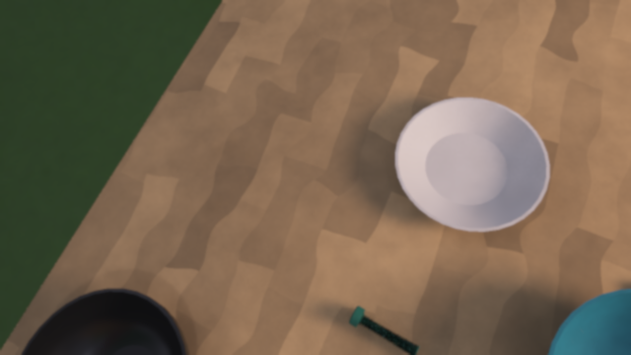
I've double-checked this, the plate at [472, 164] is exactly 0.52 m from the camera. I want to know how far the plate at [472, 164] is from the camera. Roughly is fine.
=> It's 0.52 m away.
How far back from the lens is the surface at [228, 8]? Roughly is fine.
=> That's 0.69 m.
